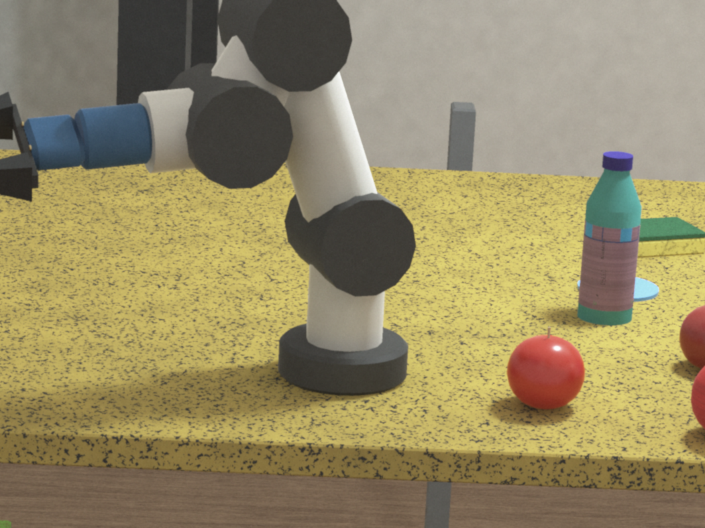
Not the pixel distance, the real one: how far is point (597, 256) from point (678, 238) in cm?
30
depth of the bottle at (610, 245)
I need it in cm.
228
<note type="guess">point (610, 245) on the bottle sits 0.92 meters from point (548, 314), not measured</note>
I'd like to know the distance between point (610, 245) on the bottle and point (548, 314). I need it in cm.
10
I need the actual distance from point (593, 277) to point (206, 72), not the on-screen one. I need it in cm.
51
